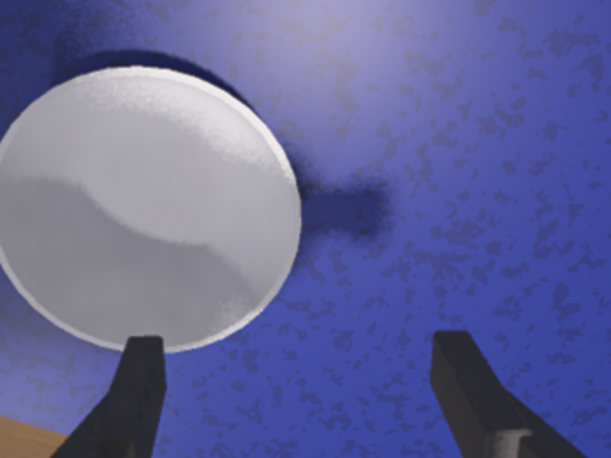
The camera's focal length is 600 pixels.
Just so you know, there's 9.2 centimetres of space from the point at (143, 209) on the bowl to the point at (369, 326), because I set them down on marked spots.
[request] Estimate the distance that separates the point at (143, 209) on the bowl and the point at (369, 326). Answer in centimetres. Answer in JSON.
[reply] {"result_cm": 9.2}
